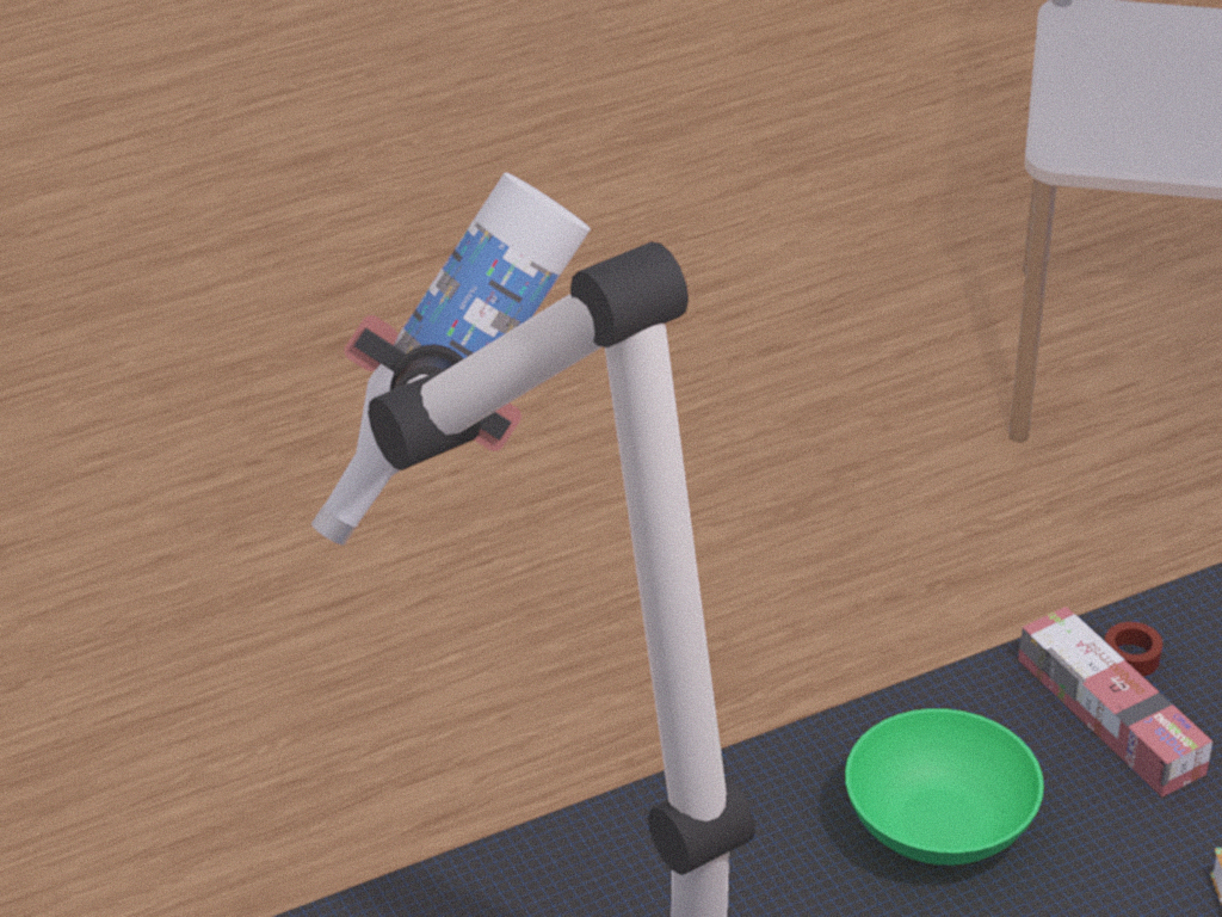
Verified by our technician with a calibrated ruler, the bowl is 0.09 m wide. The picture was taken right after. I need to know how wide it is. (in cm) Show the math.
Actual span: about 9.0 cm (given)
Answer: 9.0 cm
